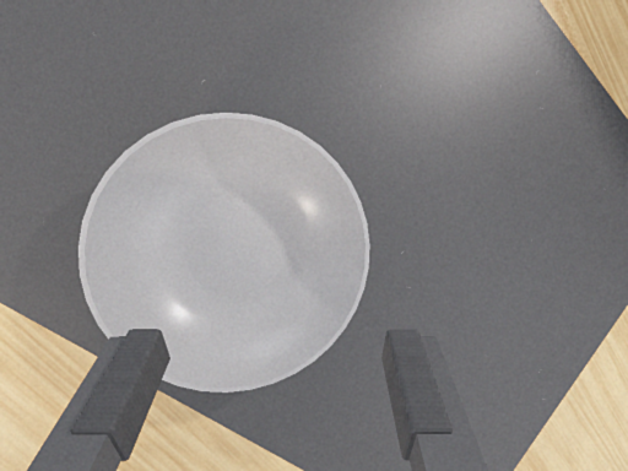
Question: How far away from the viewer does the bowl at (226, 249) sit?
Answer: 24.9 centimetres

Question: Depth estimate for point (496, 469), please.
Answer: 34.2 centimetres

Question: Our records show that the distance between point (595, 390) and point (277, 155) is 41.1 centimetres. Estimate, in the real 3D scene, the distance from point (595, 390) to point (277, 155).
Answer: 41.1 centimetres

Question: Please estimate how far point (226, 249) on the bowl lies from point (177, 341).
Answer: 6.9 centimetres

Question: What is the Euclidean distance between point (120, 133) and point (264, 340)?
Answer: 17.1 centimetres

